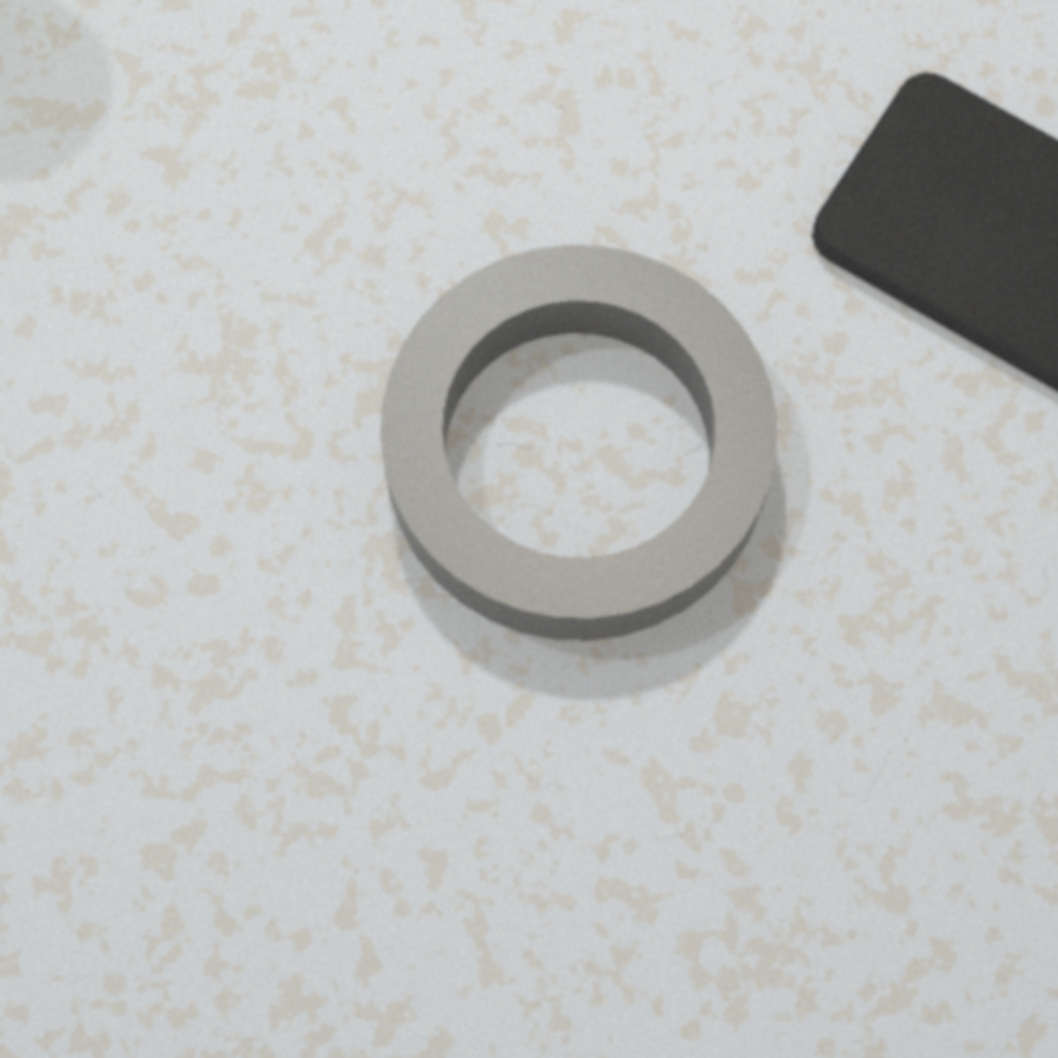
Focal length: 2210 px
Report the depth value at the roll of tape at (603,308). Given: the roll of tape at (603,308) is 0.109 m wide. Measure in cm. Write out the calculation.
True size = 10.9 cm (given)
Opposite edges: (381, 443), (775, 443)
Size in pixels = 775 - 381 = 394 px
Distance = focal length * true size / size in pixels = 2210 * 10.9 / 394 = 61.1 cm
